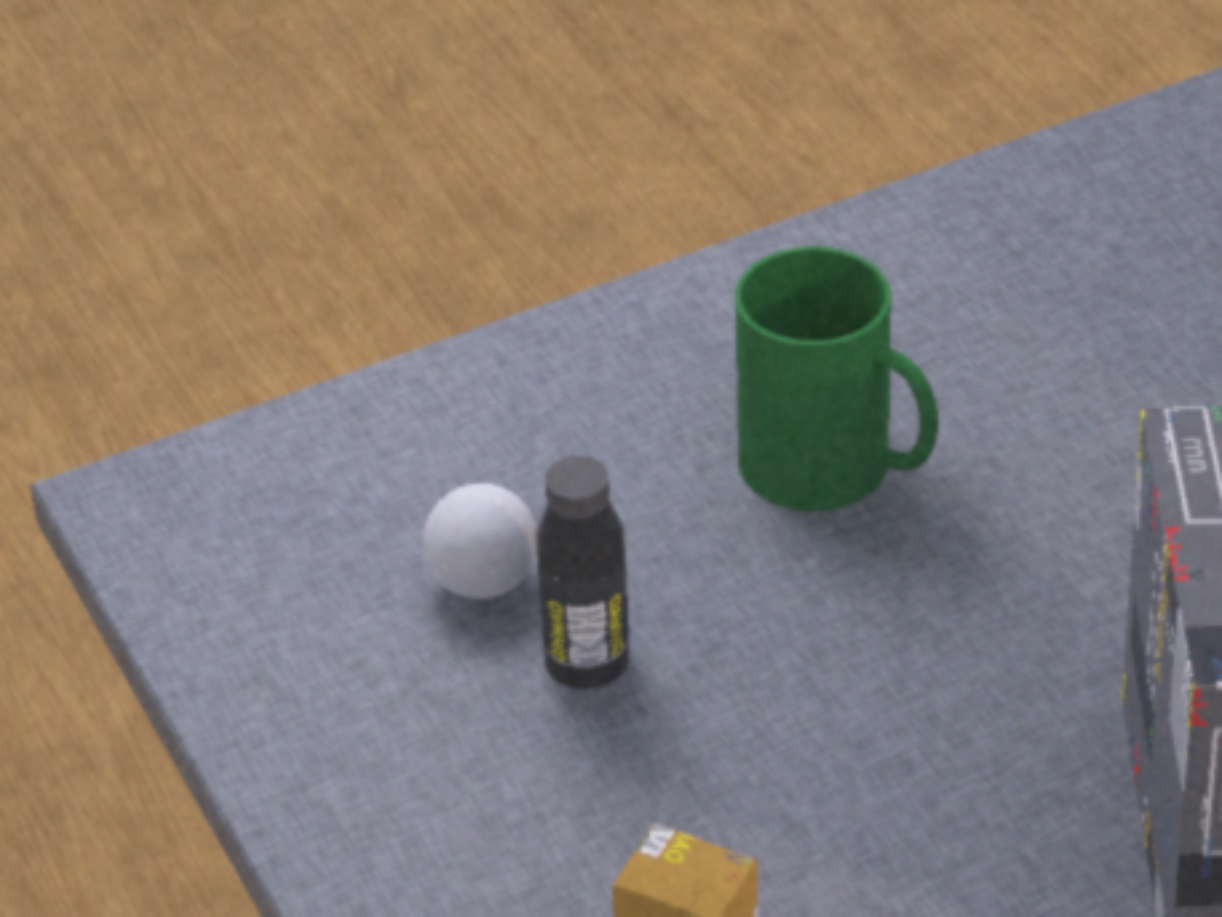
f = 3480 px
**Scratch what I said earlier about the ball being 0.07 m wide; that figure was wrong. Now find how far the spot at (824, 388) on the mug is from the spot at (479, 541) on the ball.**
0.19 m

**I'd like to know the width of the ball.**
0.05 m

